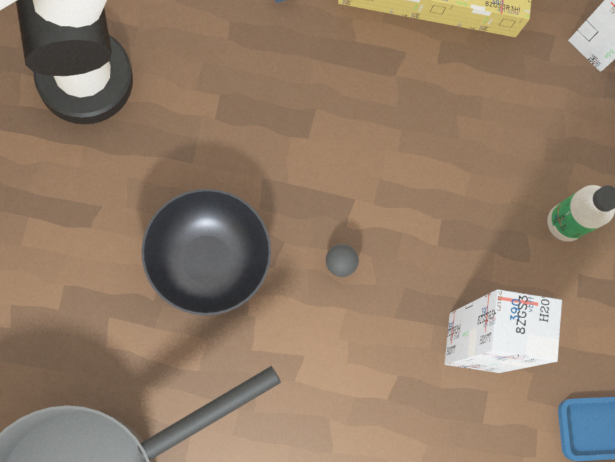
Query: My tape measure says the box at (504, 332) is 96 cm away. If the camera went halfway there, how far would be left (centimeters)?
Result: 48
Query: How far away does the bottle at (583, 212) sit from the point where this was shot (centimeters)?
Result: 110.9
